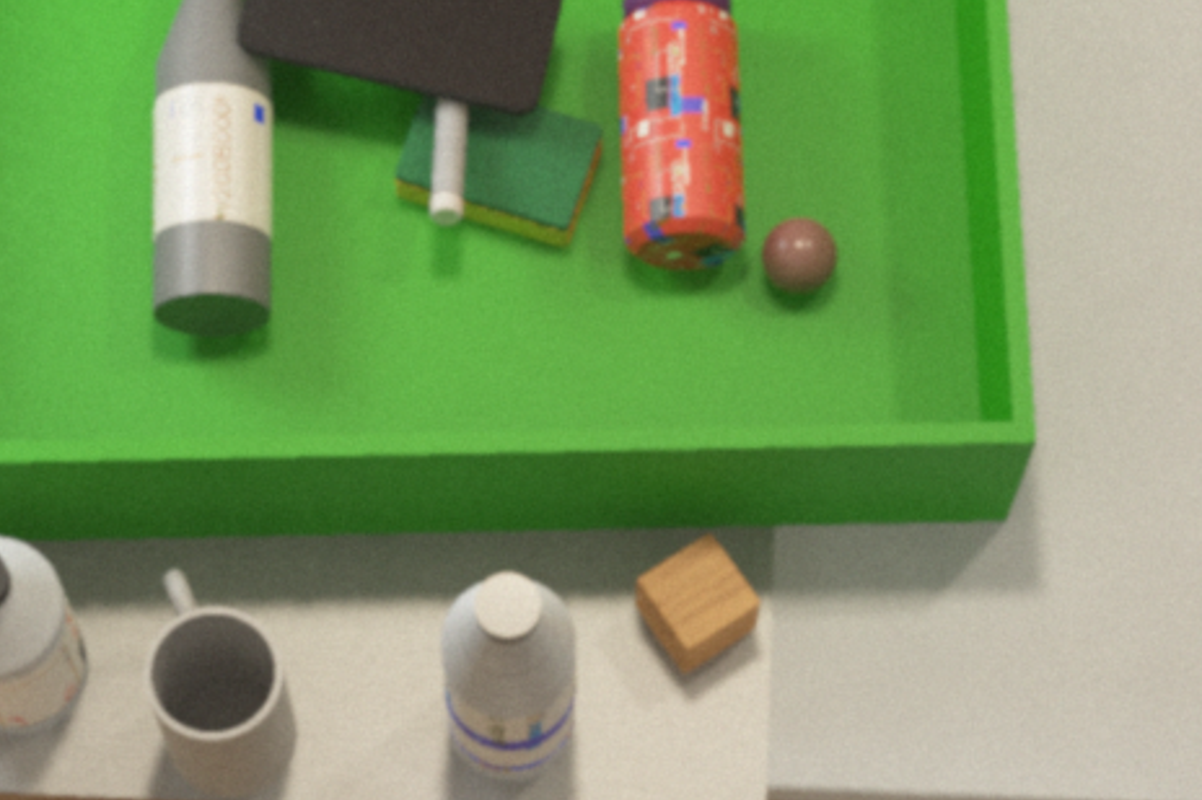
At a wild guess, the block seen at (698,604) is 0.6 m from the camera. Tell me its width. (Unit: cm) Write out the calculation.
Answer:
Depth ≈ 180.9 cm
Endpoints: (655, 630), (739, 574)
Size in pixels = √((739 − 655)² + (630 − 574)²) = 101 px
Focal length ≈ 3640 px
Real size = depth × size in pixels / focal length = 180.9 × 101 / 3640 = 5.0 cm
